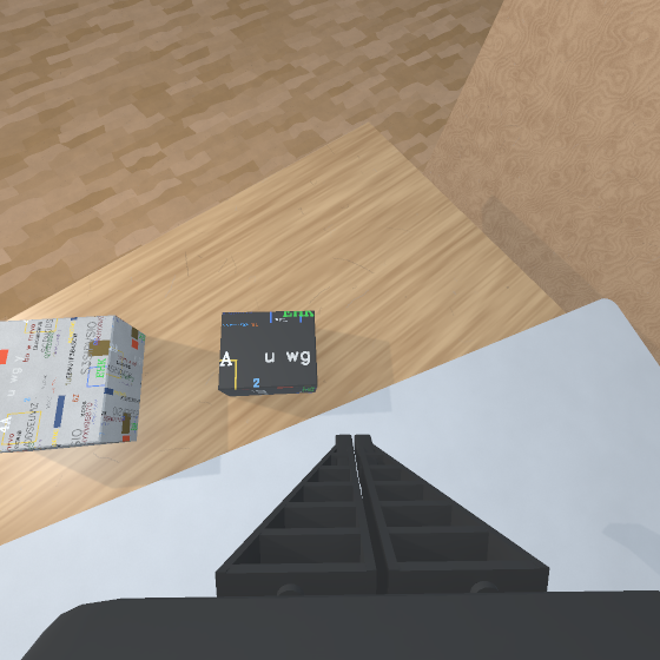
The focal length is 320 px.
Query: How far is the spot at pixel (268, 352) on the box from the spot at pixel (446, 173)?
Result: 473 millimeters.
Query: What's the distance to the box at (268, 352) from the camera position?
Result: 208 millimeters.
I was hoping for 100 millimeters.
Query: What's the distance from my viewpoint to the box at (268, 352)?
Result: 208 millimeters.
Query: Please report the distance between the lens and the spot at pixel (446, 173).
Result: 523 millimeters.
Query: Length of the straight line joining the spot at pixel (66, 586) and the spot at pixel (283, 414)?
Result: 156 millimeters.
